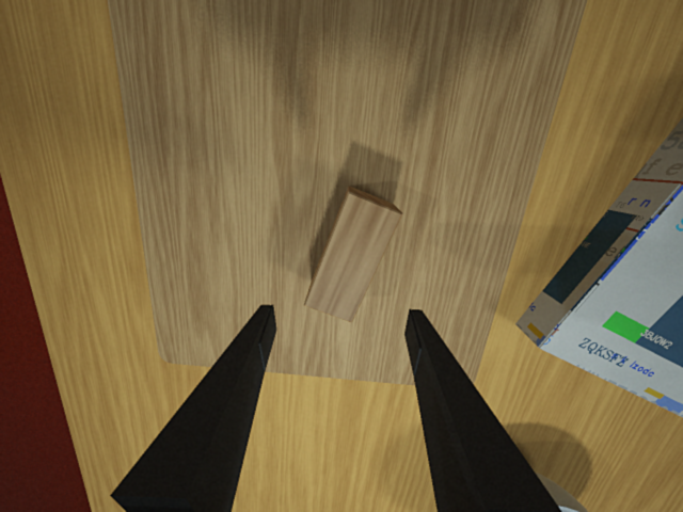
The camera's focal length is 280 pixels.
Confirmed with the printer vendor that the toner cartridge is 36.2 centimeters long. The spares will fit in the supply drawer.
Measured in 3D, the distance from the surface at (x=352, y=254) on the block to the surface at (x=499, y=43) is 15.9 centimeters.
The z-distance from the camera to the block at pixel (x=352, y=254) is 18 centimeters.
